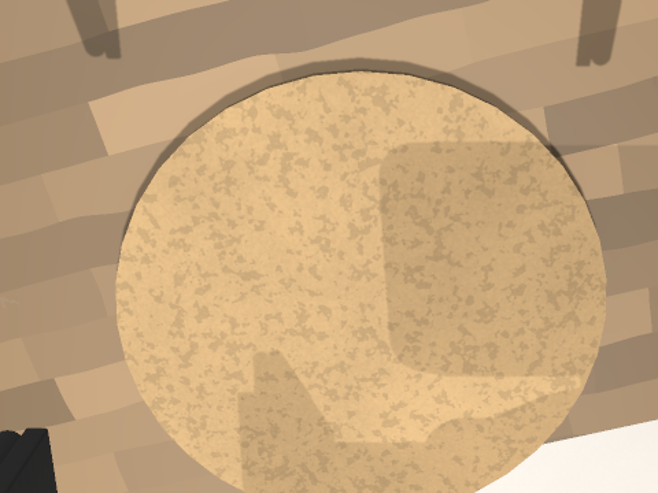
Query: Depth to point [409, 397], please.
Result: 6.5 inches
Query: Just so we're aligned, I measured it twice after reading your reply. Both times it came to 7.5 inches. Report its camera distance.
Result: 7.5 inches
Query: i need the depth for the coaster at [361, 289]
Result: 7.1 inches
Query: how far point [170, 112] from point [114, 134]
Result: 0.6 inches
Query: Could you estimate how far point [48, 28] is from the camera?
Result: 6.5 inches
